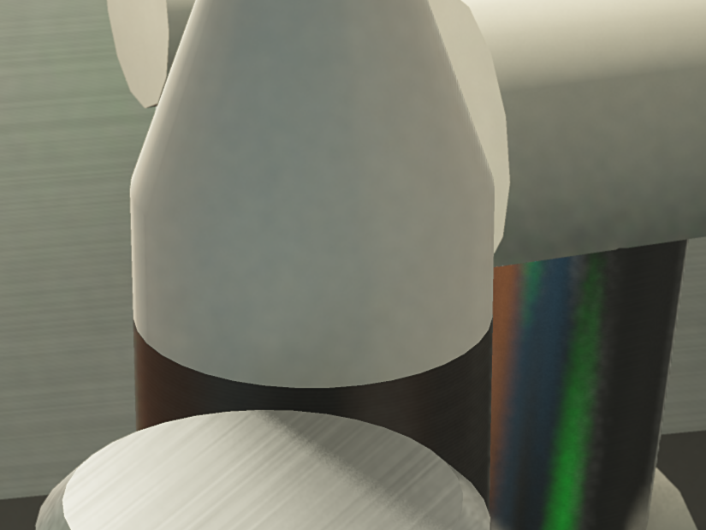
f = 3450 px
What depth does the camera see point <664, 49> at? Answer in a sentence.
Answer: It's 1.177 metres away.
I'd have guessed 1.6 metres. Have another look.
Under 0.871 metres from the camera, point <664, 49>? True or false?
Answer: False
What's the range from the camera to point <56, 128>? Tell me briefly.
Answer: Approximately 1.752 metres.
